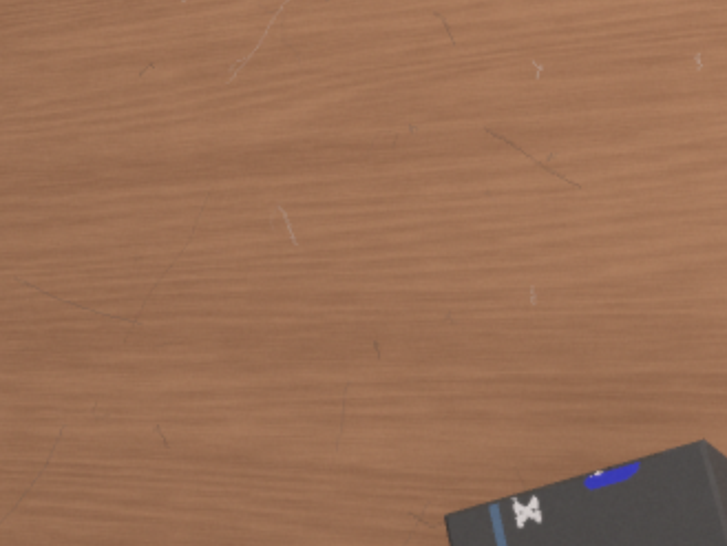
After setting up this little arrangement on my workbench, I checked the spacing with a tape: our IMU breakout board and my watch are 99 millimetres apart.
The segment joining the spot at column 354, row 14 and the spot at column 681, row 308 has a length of 104 millimetres.
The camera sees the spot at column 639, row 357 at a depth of 219 millimetres.
